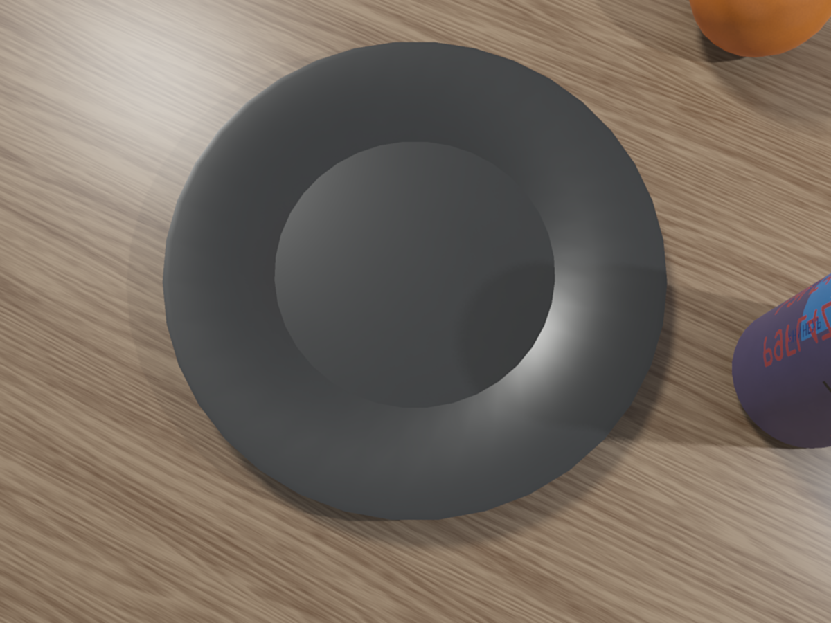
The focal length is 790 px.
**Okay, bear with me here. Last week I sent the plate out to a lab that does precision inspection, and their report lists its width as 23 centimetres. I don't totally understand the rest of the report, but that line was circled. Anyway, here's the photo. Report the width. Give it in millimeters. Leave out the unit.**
230

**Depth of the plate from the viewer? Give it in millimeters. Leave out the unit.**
372

